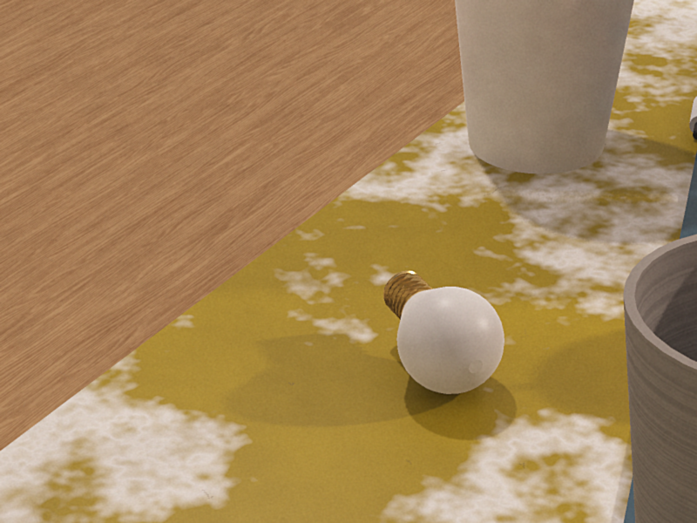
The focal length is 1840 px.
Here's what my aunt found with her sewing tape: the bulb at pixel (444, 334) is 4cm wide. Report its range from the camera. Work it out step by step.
Actual size ~ 4.0 cm, as given
Opposite edges: (397, 341), (497, 314)
Size in pixels = sqrt((497 - 397)**2 + (341 - 314)**2) = 104 px
Distance = focal length * actual size / size in pixels = 1840 * 4.0 / 104 = 70.8 cm
